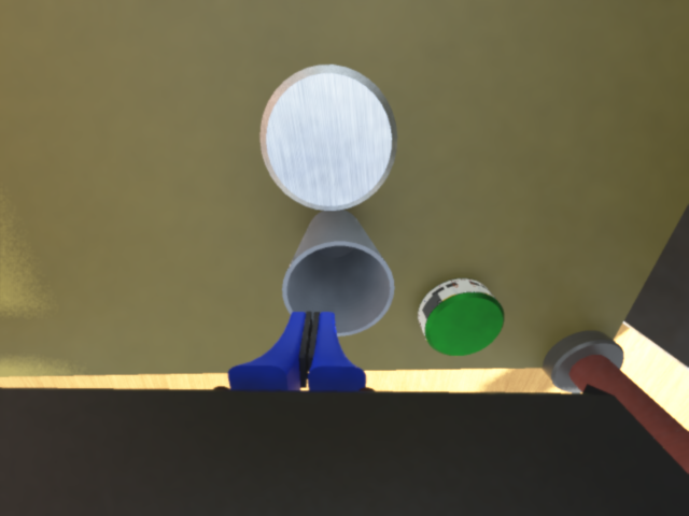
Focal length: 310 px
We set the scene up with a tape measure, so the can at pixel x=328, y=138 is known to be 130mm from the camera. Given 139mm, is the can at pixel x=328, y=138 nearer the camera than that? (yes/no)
Yes.
